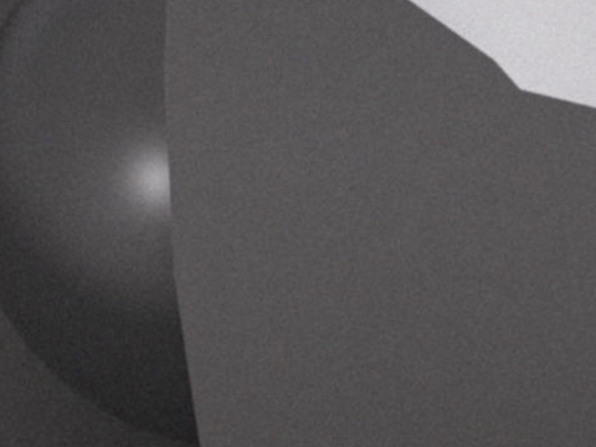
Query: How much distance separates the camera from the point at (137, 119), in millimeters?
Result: Around 471mm.
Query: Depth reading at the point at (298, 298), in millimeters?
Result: Around 287mm.
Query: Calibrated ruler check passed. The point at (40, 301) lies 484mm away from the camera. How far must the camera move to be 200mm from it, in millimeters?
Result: 284mm.
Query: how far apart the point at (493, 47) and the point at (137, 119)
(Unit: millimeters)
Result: Around 192mm.
